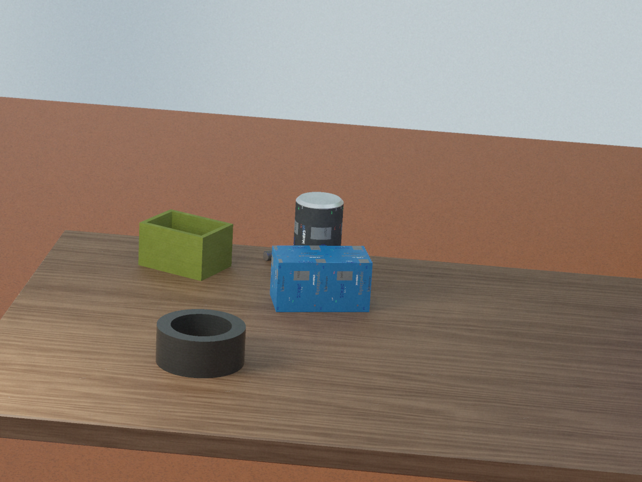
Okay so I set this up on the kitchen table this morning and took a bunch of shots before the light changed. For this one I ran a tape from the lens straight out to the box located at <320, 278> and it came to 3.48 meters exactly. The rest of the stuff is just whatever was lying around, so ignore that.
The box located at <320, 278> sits 3.48 meters from the camera.
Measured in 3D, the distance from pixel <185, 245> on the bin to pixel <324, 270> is 0.3 meters.
